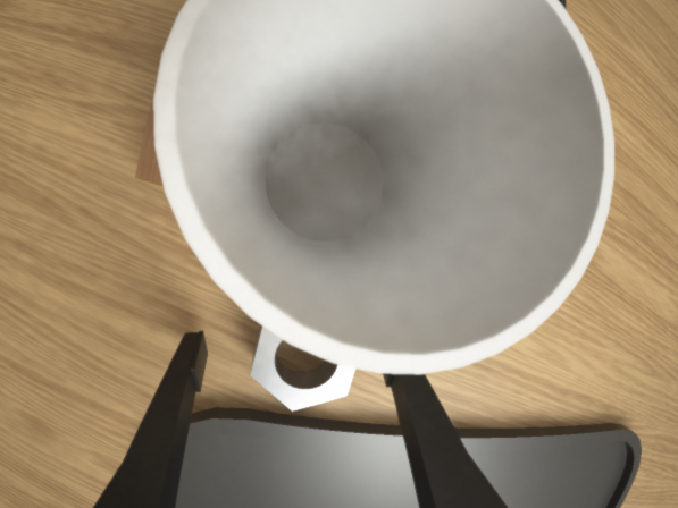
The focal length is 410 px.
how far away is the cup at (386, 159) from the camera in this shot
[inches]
roughly 6.2 in
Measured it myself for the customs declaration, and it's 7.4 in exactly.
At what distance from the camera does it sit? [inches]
7.4 in
